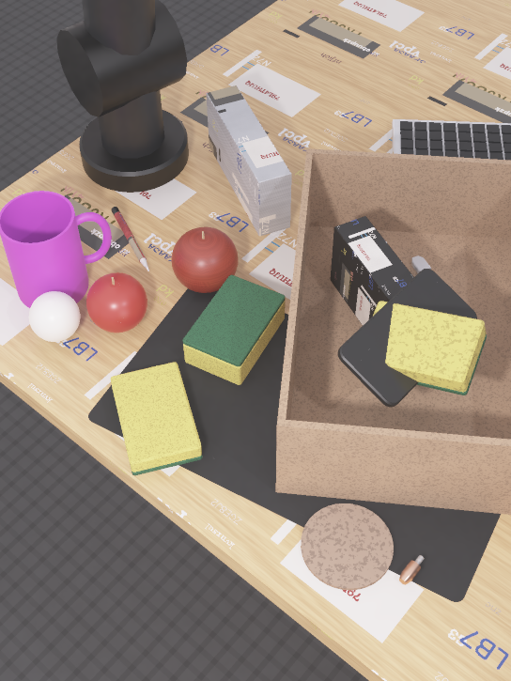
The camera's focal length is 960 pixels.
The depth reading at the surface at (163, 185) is 49in.
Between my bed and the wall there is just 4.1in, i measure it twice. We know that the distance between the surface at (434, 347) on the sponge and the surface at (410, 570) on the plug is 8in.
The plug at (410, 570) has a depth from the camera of 35in.
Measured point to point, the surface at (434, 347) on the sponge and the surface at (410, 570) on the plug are 8in apart.
